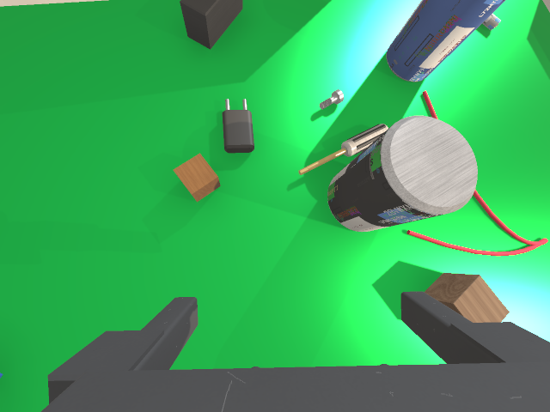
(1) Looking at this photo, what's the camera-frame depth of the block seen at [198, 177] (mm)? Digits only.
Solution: 217
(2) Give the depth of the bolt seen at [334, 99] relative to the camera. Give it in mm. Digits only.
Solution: 280
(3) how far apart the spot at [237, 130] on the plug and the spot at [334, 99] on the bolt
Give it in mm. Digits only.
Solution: 124
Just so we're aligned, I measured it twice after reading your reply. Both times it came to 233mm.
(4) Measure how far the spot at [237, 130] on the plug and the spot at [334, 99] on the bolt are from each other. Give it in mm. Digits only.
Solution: 233
